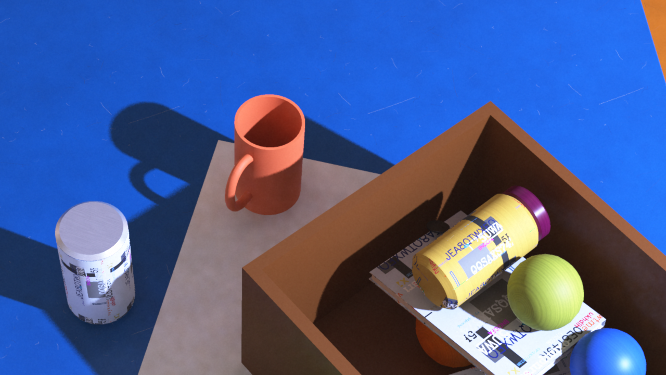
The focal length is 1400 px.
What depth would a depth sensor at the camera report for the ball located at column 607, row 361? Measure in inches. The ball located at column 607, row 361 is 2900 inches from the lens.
Roughly 47.9 inches. The 2900 inches figure must have the wrong number or unit.
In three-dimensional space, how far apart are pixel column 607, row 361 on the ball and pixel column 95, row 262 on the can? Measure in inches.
Around 18.2 inches
